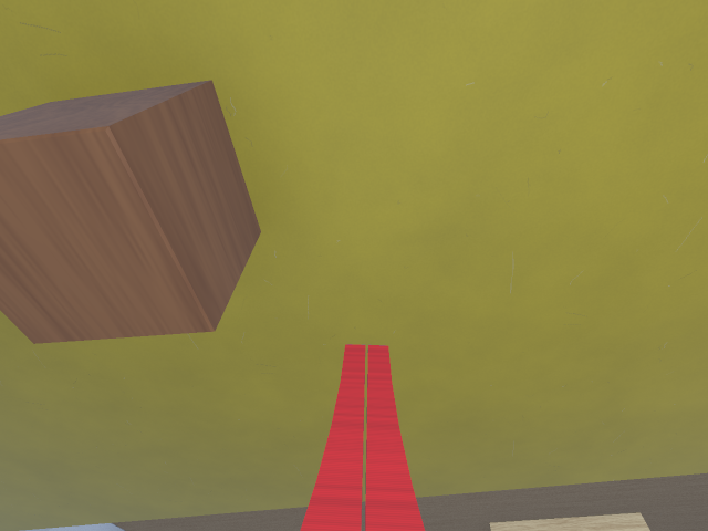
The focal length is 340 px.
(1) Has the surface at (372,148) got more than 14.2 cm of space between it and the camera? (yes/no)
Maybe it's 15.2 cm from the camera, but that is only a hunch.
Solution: No.
